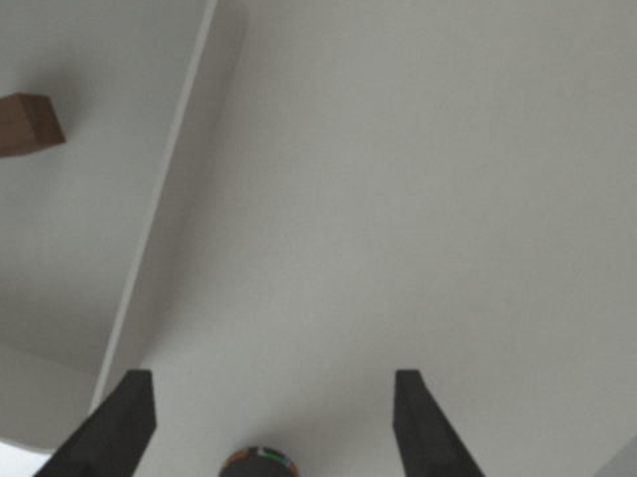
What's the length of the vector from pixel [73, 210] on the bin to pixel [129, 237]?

Just about 3 centimeters.

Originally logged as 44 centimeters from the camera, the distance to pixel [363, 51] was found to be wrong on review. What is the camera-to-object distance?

Pixel [363, 51] sits about 23 centimeters away.

